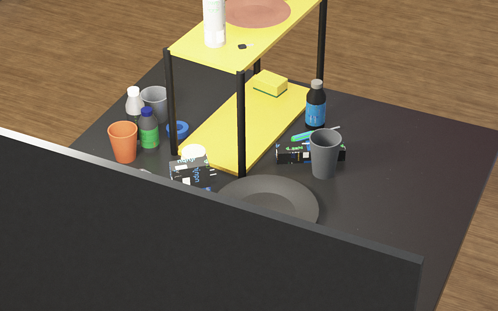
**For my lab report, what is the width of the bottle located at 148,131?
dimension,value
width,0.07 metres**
0.07 metres

